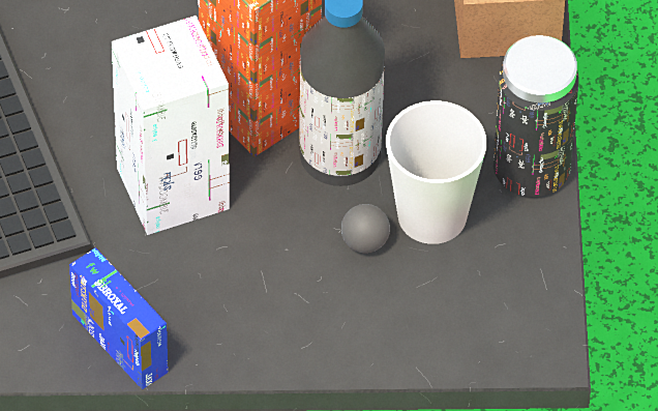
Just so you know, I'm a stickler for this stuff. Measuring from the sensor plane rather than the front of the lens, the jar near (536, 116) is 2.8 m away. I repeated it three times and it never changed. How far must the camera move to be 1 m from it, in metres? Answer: 1.8 m
